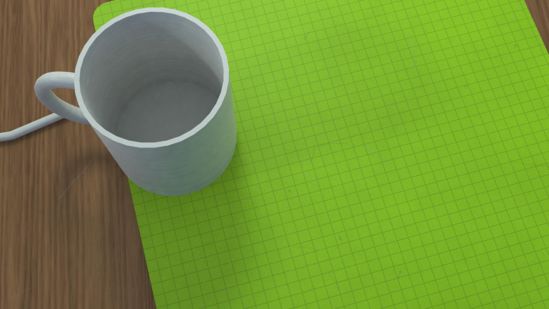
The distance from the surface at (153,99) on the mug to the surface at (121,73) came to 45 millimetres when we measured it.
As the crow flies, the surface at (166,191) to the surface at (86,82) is 97 millimetres.
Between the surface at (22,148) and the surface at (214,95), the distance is 141 millimetres.
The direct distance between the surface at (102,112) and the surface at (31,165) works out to 80 millimetres.
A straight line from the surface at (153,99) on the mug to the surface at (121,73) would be 45 millimetres long.
